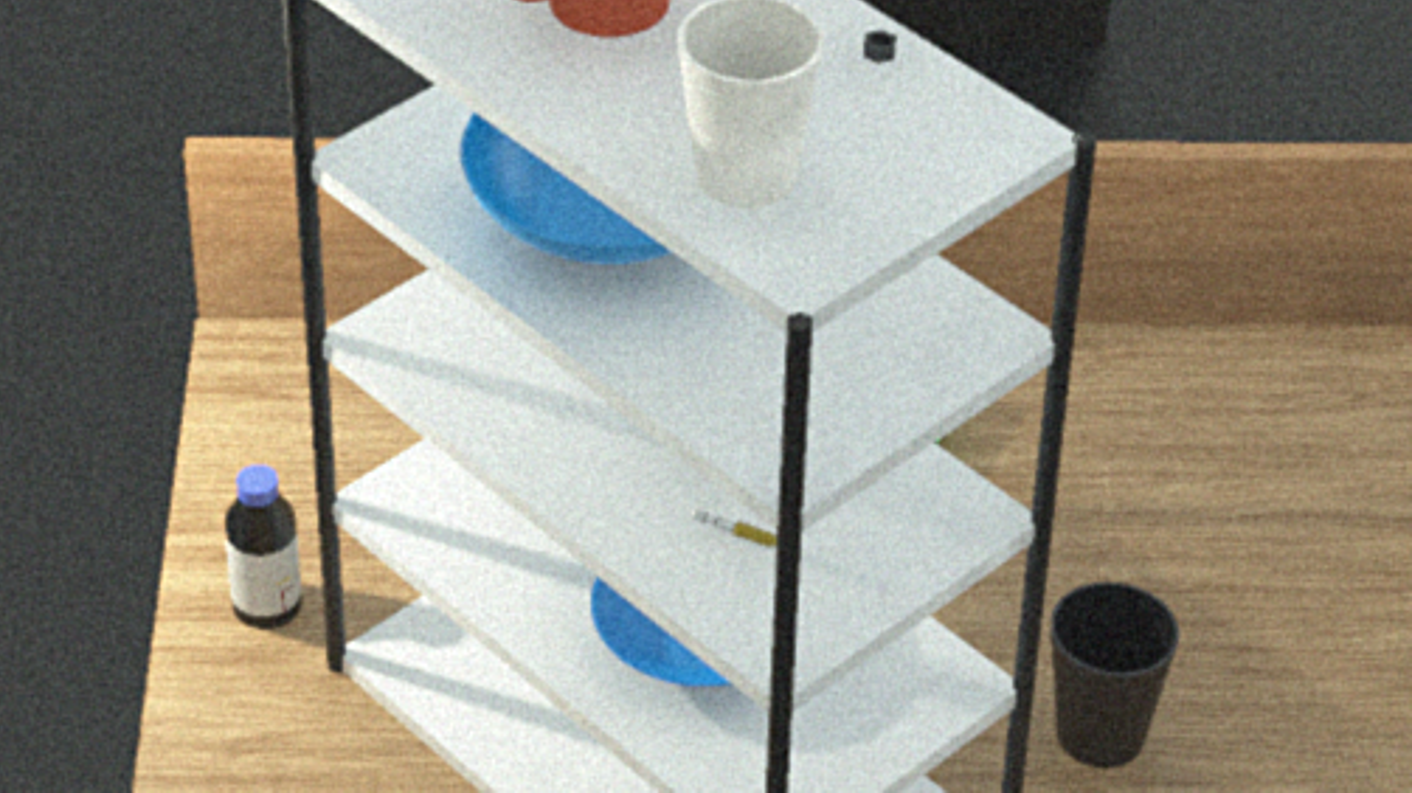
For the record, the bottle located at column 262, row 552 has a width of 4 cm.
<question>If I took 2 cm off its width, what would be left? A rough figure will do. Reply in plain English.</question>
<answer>Going by the figure you gave, it's 2 cm.</answer>
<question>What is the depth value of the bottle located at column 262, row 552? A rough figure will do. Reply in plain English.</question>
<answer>That's 215 cm.</answer>
